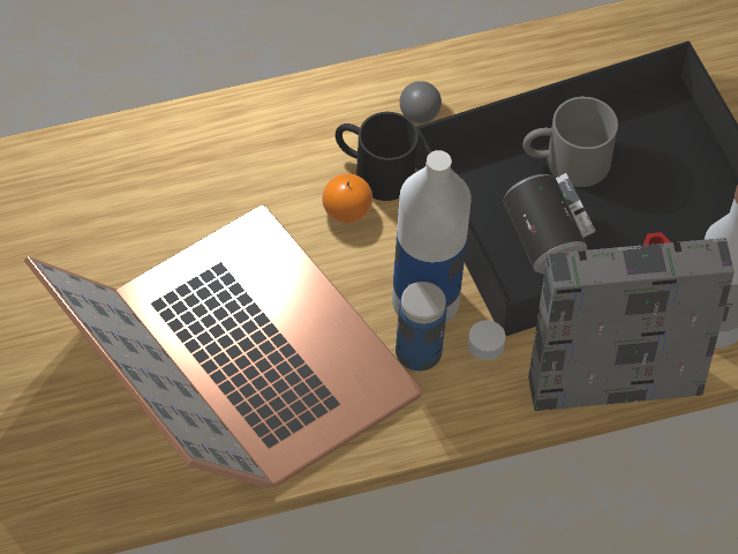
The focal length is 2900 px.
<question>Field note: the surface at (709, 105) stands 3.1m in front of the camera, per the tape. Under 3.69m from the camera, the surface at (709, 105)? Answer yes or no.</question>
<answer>yes</answer>
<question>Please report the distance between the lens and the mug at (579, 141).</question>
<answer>approx. 3.1m</answer>
